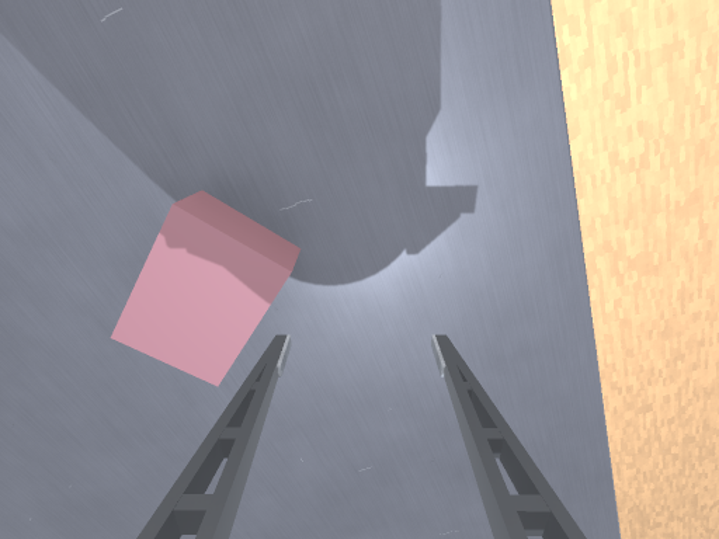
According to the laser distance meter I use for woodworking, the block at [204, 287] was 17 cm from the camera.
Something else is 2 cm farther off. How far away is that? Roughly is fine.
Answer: 19 cm
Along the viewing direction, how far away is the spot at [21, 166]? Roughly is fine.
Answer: About 18 cm
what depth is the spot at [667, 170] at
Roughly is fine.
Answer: About 119 cm
